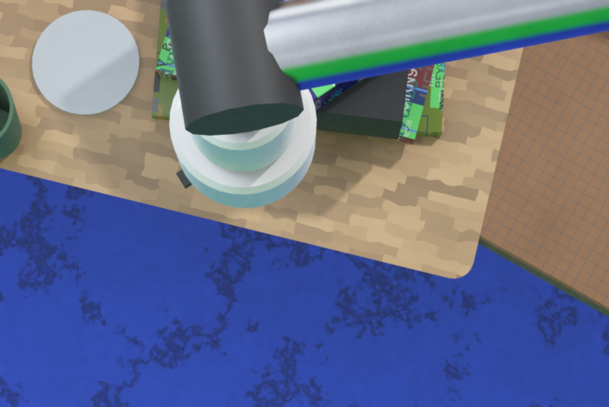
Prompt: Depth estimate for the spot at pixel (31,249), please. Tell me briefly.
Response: Somewhere near 2.083 m.

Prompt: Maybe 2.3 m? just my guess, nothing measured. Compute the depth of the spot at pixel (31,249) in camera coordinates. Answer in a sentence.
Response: I'd estimate 2.083 m.

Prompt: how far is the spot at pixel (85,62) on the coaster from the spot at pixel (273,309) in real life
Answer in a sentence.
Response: It comes to 0.763 m.

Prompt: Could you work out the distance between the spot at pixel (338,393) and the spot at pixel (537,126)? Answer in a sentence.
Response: The distance is about 0.773 m.

